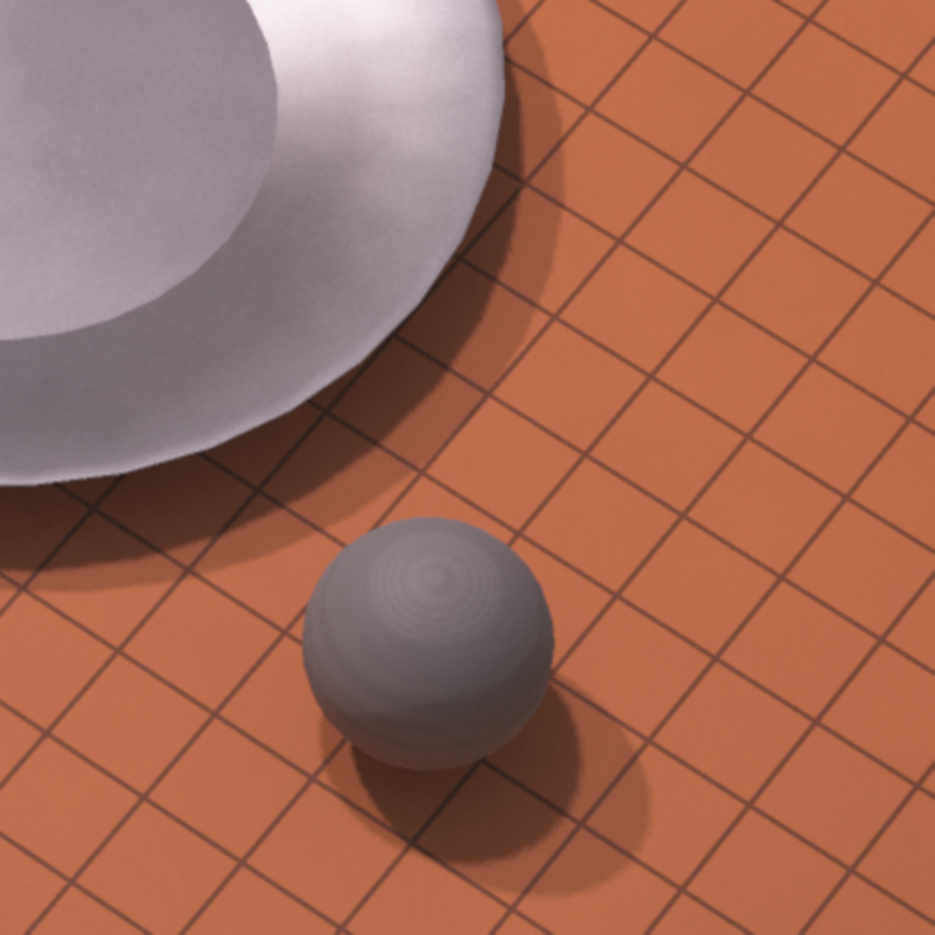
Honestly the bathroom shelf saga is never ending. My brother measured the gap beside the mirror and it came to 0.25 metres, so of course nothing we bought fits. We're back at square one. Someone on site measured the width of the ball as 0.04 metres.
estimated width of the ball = 0.04 metres
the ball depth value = 1.13 metres
